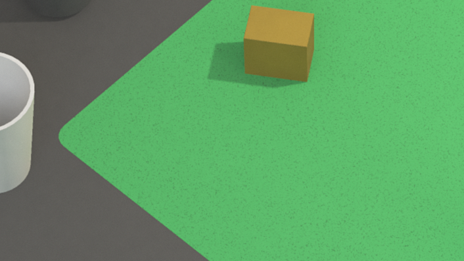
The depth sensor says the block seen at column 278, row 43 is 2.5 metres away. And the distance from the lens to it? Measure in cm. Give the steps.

Distance ≈ 250.0 cm (your figure)
Answer: 250.0 cm
